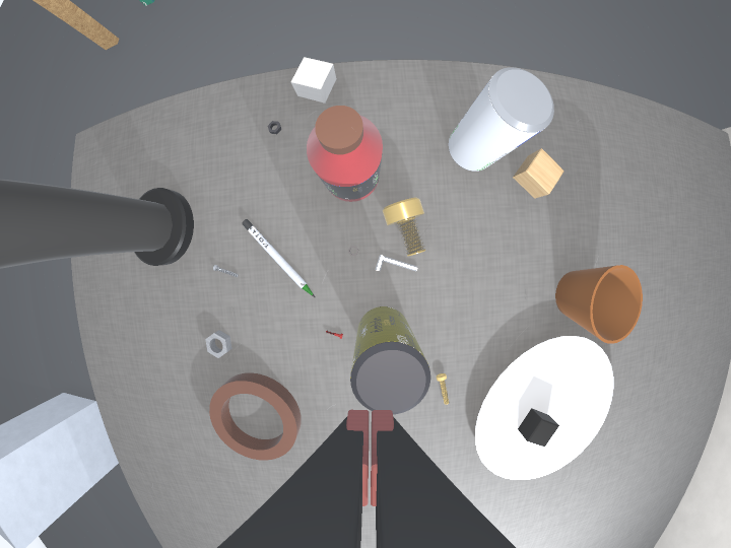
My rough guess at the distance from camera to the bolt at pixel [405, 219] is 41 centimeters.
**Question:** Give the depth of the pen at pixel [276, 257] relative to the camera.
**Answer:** about 31.8 centimeters

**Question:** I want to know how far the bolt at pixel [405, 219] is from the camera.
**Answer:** about 29.3 centimeters

